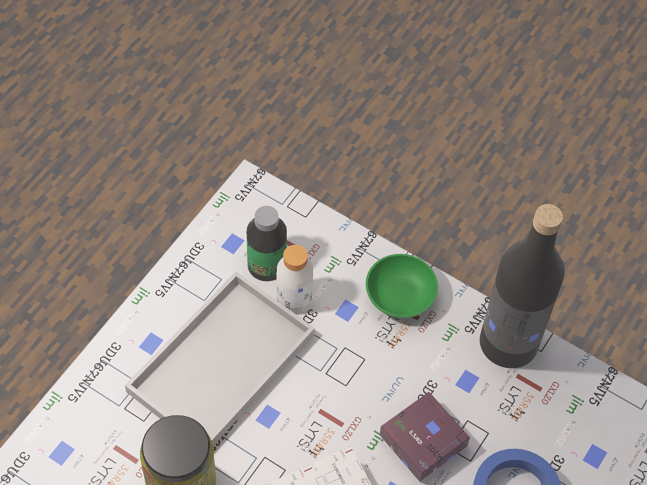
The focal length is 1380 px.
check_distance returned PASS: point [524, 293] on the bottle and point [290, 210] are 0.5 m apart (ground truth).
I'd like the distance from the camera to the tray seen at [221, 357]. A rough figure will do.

about 2.2 m

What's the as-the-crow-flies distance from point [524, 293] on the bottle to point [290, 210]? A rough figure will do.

0.5 m

